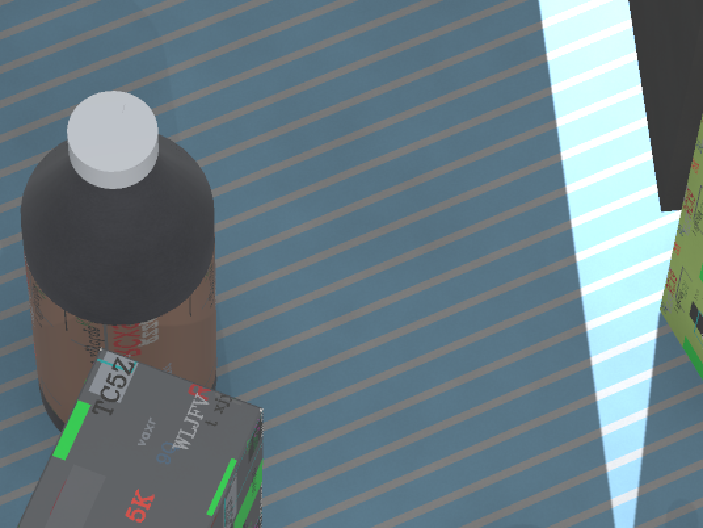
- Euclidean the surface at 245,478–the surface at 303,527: 0.14 m.
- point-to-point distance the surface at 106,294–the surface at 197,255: 0.03 m.
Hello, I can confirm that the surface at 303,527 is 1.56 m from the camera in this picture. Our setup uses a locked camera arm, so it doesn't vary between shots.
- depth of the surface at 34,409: 1.58 m.
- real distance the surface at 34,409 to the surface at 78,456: 0.19 m.
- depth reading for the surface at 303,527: 1.56 m.
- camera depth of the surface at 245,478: 1.42 m.
